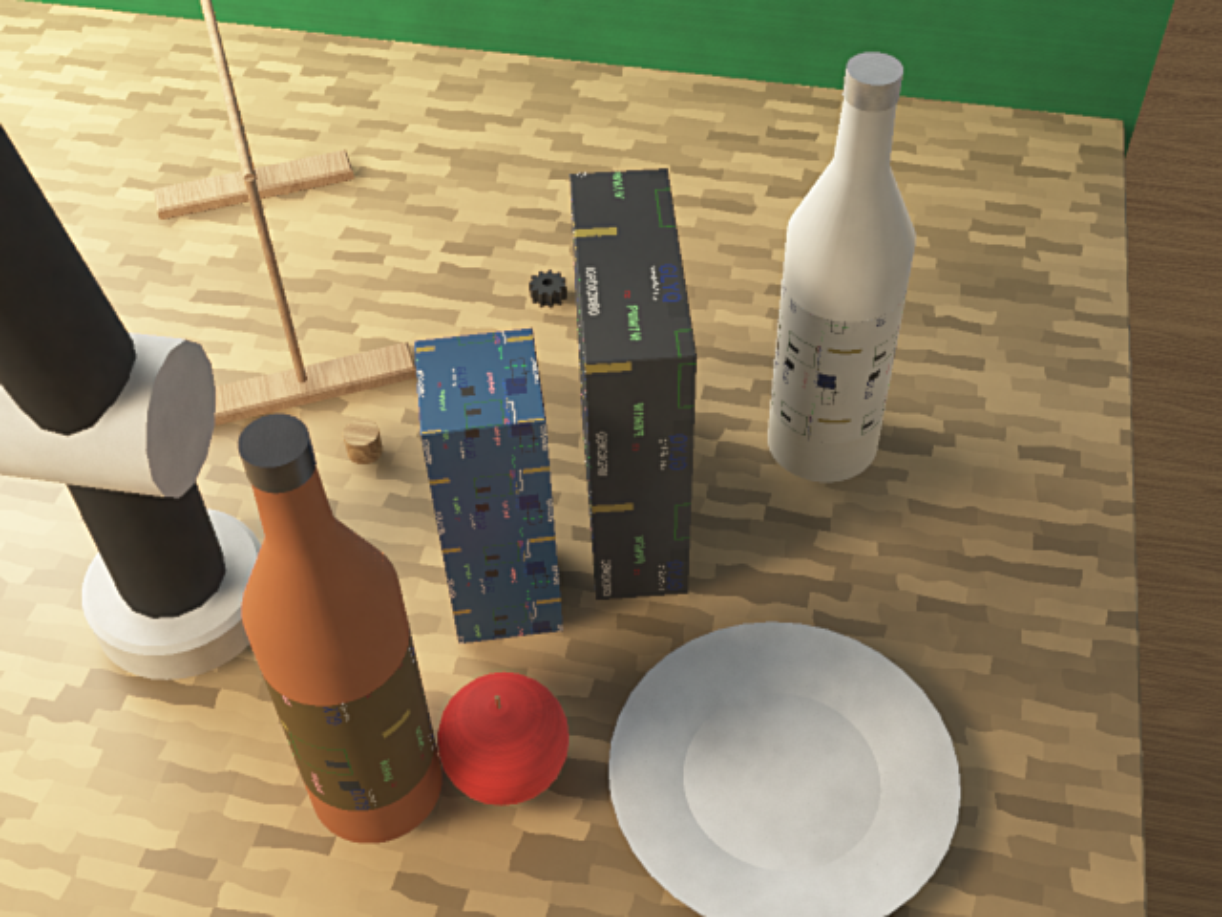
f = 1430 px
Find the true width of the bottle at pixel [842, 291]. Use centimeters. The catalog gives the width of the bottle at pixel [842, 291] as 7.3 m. That 7.3 m doesn't fit this picture. I'd estimate 7.3 cm.
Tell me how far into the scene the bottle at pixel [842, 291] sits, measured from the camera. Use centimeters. 83.6 cm
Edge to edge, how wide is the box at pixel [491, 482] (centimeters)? 6.4 cm
